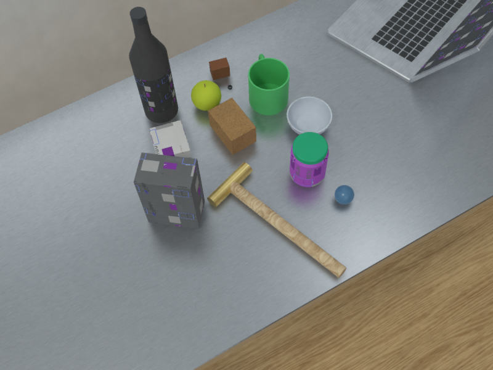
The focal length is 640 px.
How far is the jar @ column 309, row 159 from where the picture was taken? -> 4 ft
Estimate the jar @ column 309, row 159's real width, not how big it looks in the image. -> 0.2 ft
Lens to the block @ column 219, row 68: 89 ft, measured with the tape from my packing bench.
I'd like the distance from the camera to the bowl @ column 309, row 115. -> 4.6 ft
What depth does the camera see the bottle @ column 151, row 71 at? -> 4.1 ft
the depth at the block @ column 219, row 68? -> 89 ft can't be right. It looks like about 4.7 ft.
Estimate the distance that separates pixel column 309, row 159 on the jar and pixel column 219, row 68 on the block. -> 1.1 ft
